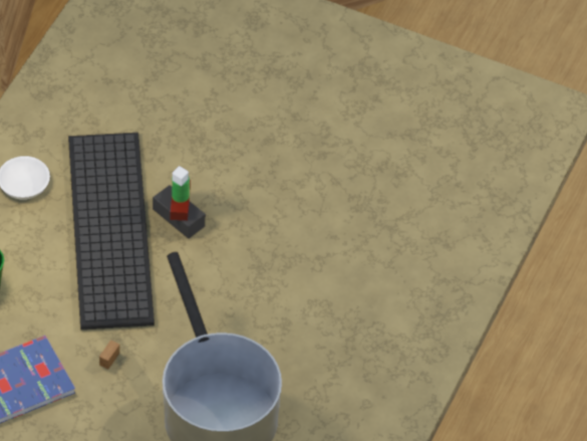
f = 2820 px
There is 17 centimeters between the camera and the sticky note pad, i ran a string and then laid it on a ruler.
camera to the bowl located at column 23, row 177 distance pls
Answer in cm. About 513cm.
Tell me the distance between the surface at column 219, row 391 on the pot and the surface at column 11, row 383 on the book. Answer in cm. About 36cm.
